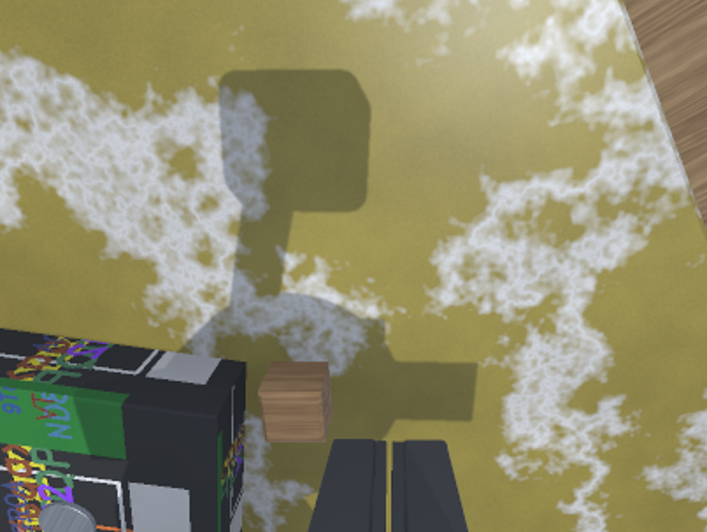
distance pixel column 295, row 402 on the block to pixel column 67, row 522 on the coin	0.09 m
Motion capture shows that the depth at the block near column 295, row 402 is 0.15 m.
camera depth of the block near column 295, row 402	0.15 m
